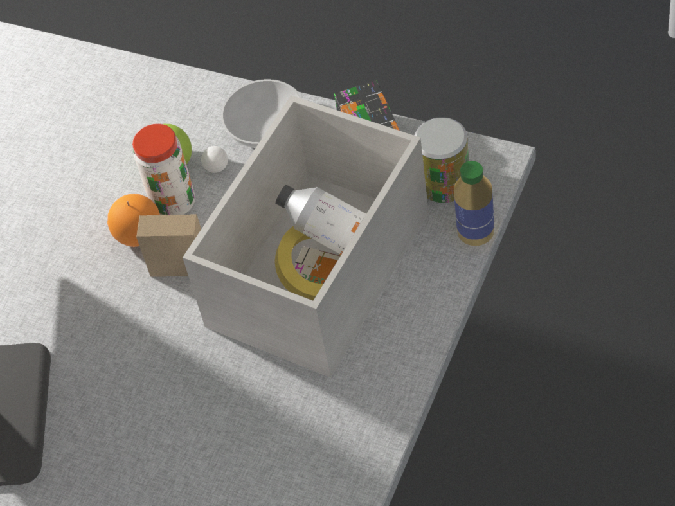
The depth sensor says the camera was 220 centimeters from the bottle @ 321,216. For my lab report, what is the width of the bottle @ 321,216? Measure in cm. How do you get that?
Depth ~ 220.0 cm (your figure)
Edges: (305, 234), (328, 193)
Size in pixels = sqrt((328 - 305)**2 + (234 - 193)**2) = 47 px
Focal length ~ 1650 px
True size = depth * size in pixels / focal length = 220.0 * 47 / 1650 = 6.3 cm
